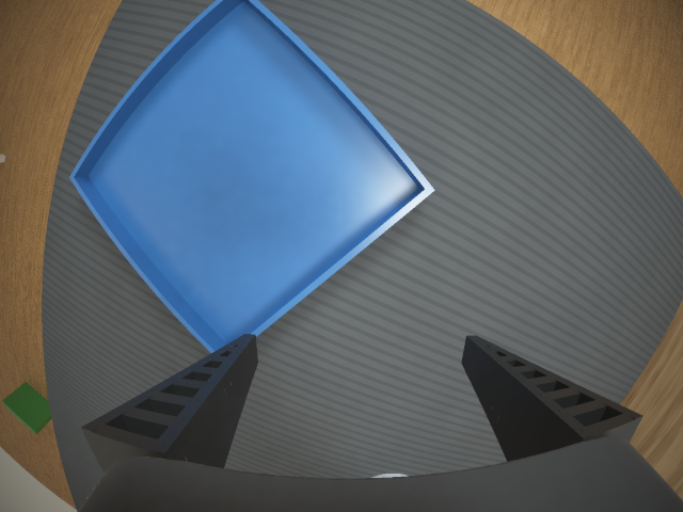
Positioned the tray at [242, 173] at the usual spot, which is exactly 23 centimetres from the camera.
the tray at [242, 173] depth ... 23 centimetres.
